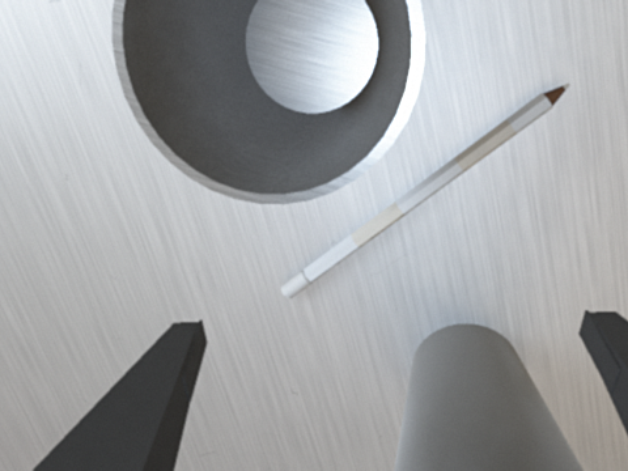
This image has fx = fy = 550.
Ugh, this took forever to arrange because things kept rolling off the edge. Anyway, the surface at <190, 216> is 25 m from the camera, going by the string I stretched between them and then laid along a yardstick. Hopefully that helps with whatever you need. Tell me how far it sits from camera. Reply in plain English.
25 m can't be right. It looks like about 25 cm.
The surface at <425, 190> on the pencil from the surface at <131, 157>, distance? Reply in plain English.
The distance is about 13 cm.
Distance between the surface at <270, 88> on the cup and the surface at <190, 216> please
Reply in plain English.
Roughly 7 cm in a straight line.
